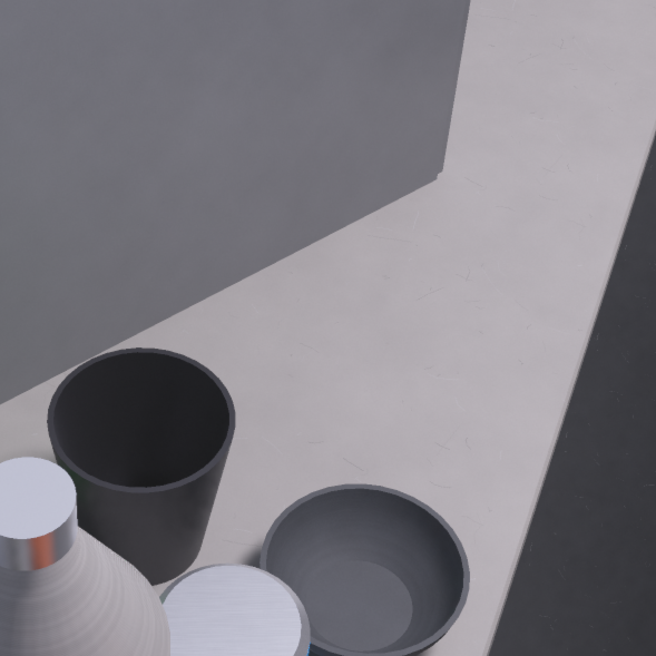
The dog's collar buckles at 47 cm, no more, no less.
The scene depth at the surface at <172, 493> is 79 cm.
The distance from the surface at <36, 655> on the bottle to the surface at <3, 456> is 40 cm.
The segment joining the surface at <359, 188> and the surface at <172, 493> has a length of 30 cm.
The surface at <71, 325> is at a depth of 93 cm.
